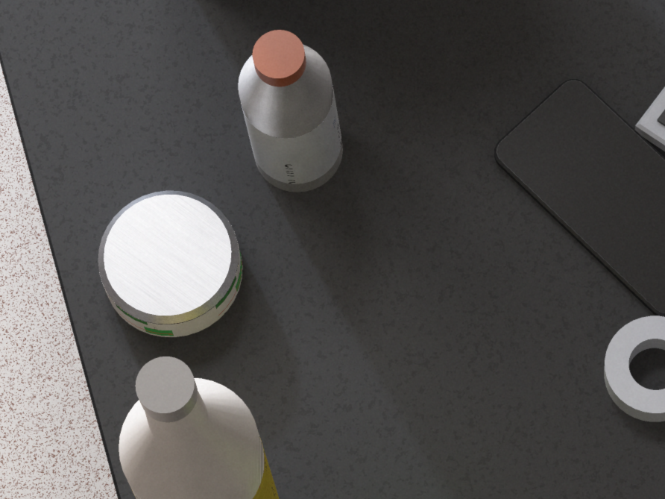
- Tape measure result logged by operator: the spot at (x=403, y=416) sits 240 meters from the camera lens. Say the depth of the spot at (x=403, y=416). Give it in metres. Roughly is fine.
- 240 meters can't be right. It looks like about 1.9 meters.
